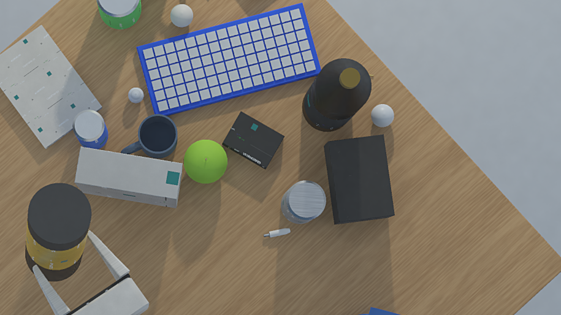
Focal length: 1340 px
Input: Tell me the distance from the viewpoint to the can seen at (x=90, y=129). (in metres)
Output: 2.2 metres.
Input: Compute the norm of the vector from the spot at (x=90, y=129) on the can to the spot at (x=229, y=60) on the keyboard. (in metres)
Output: 0.3 metres.
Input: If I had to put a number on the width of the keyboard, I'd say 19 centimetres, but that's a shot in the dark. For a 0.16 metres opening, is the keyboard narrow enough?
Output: Yes.
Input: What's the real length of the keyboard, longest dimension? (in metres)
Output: 0.3 metres.
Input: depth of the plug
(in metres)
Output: 2.32 metres.
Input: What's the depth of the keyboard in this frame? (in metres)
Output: 2.33 metres.
